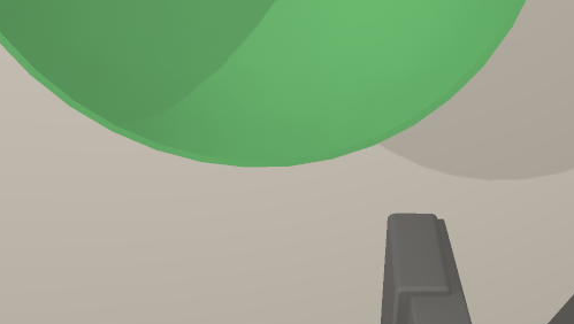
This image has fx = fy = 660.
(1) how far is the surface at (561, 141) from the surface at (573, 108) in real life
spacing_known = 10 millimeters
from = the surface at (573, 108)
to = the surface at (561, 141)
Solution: I get 10 millimeters.
